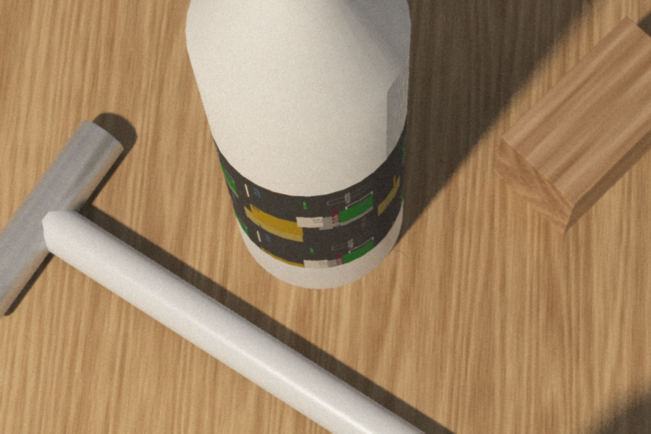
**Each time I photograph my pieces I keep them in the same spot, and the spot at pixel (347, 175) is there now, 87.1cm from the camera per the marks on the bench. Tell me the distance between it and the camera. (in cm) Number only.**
87.1

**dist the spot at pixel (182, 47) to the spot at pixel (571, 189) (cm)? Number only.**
30.5

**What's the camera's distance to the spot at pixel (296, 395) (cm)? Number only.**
103.2

